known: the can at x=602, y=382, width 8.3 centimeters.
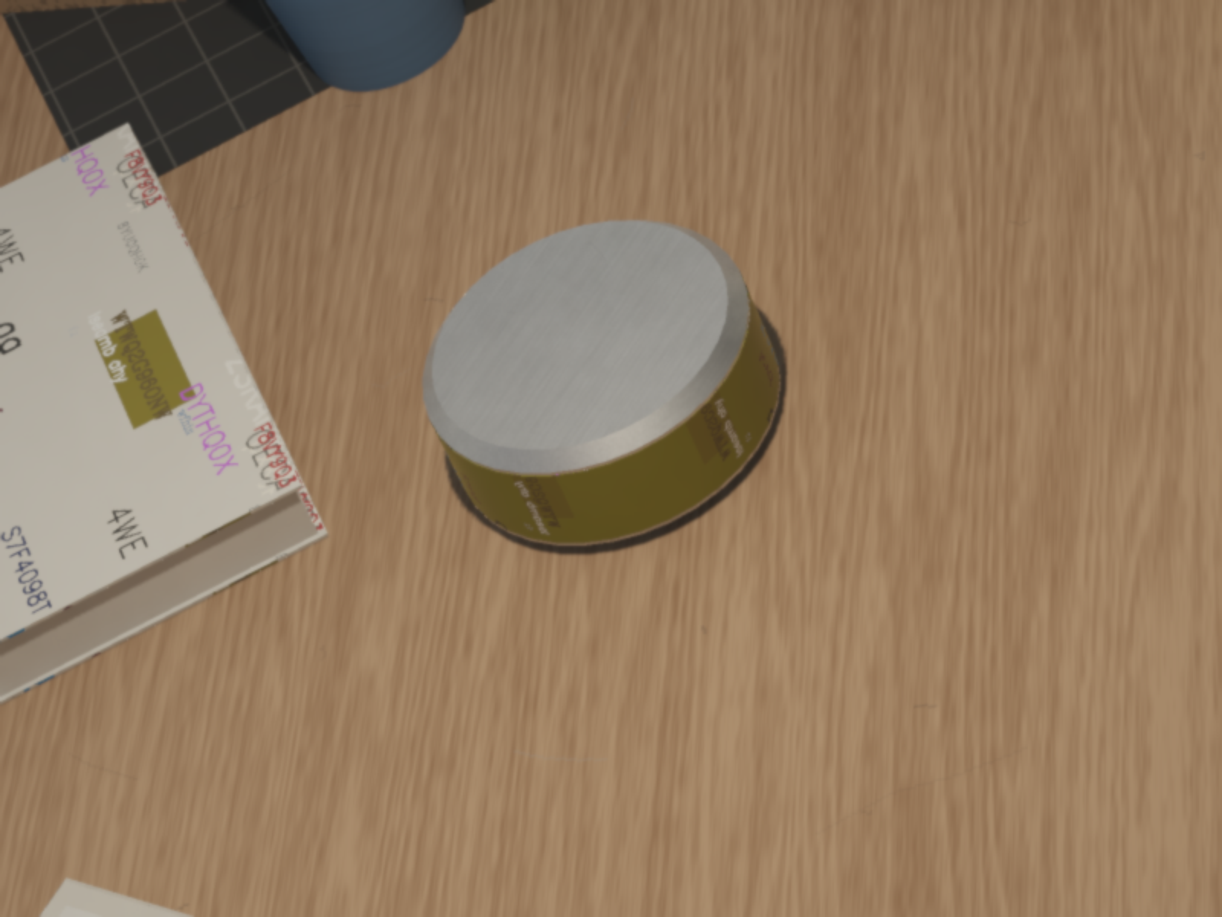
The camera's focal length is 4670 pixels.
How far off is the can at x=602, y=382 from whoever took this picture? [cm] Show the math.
Actual span = 8.3 cm (as stated)
Edges: (445, 449), (758, 315)
Span in pixels = √((758 − 445)² + (449 − 315)²) = 340 px
Distance from the camera = focal length × actual span ÷ span in pixels = 4670 × 8.3 ÷ 340 = 114.0 cm
